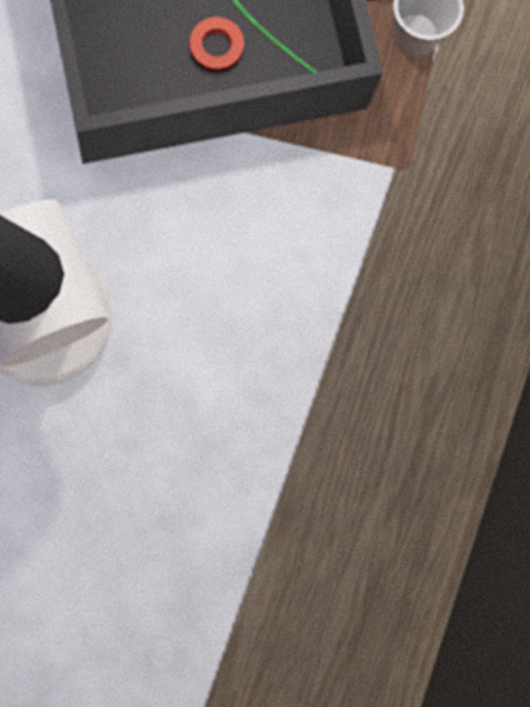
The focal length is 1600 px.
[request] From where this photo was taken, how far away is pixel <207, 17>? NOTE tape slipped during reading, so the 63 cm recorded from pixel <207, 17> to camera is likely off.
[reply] 165 cm
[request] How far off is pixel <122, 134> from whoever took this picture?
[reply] 154 cm
